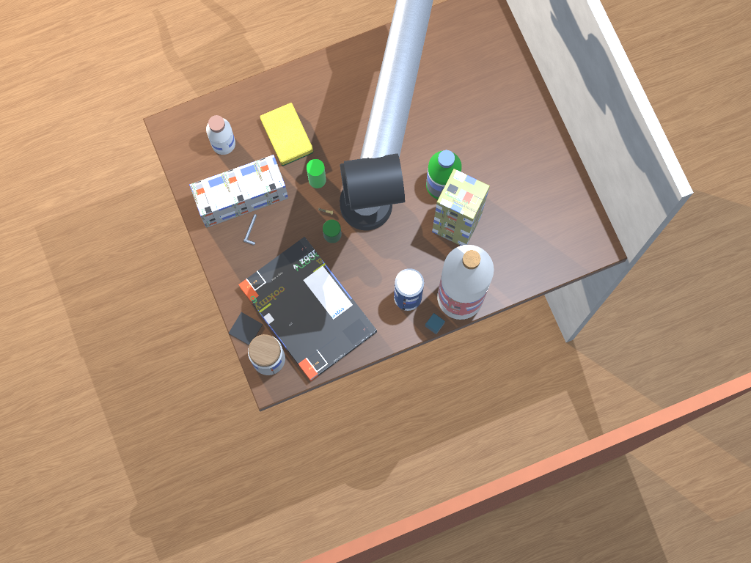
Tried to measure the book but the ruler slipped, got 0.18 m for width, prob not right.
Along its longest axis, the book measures 0.23 m.
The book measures 0.15 m across.
